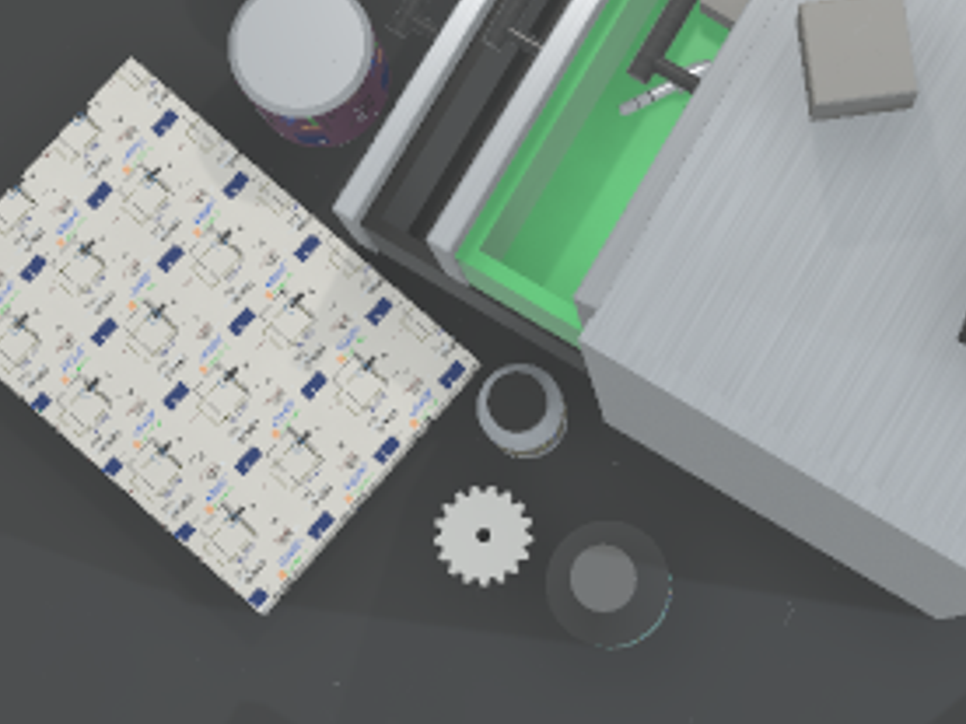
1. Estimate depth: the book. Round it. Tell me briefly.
Roughly 1.8 meters from the viewpoint.
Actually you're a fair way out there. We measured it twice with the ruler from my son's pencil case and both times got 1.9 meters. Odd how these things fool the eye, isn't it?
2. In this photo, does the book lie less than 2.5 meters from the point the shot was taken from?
Yep.
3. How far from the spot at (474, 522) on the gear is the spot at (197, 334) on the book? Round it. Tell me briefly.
Straight line: 0.2 meters.
